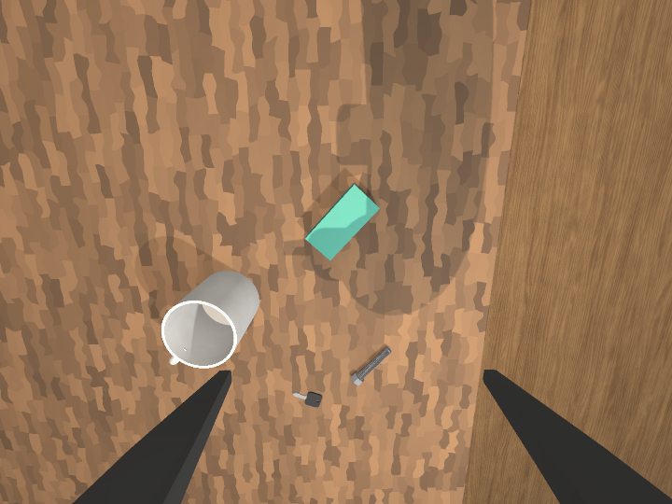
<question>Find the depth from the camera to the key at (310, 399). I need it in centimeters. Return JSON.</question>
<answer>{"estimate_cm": 48}</answer>
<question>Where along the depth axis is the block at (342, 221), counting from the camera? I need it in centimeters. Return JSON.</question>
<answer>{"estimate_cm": 38}</answer>
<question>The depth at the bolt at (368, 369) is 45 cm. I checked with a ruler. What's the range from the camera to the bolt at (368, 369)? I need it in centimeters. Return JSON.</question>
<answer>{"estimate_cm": 45}</answer>
